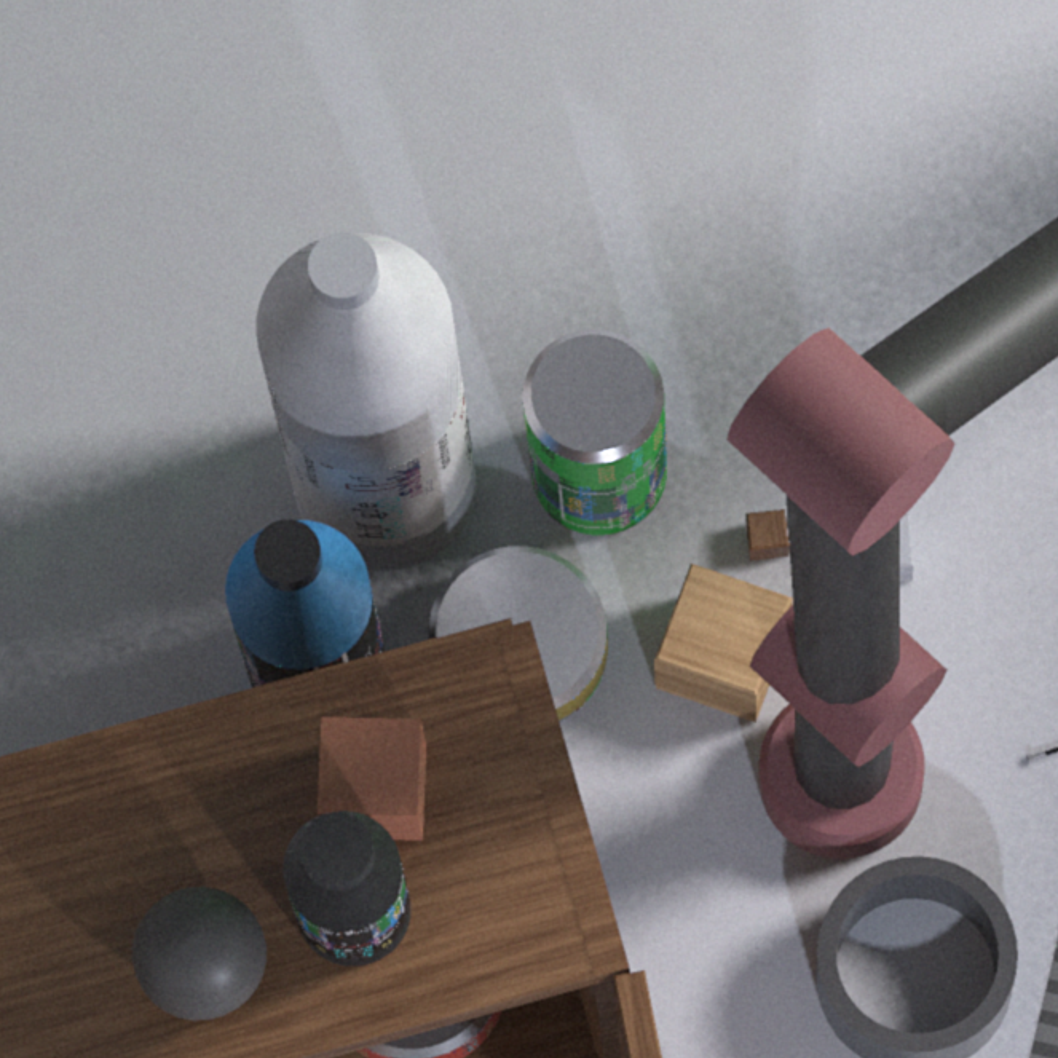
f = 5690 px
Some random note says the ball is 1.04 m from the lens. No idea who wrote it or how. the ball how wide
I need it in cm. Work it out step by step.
Depth ≈ 239.5 cm
Opposite edges: (133, 953), (265, 953)
Apparent size = 265 − 133 = 132 px
True size = depth × apparent size / focal length = 239.5 × 132 / 5690 = 5.6 cm
